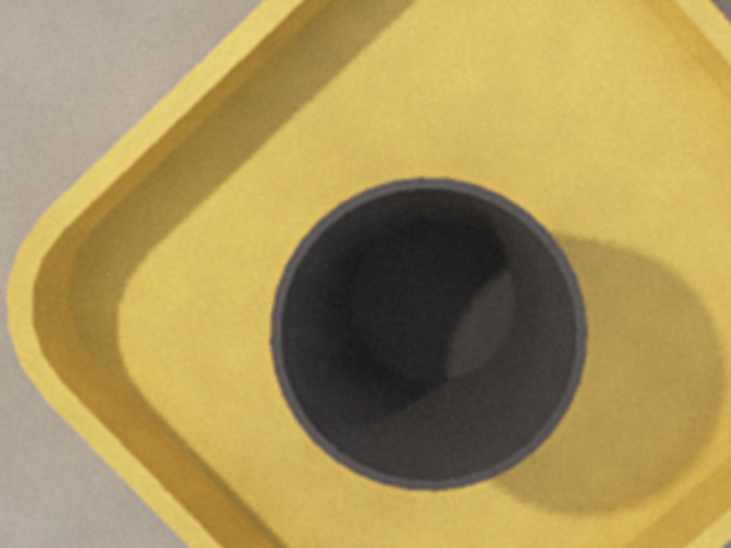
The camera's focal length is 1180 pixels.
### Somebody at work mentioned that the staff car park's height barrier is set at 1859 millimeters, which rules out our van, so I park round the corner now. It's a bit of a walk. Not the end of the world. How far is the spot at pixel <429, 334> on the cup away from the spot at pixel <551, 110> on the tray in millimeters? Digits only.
86

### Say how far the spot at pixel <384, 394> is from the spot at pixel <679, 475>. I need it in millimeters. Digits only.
111

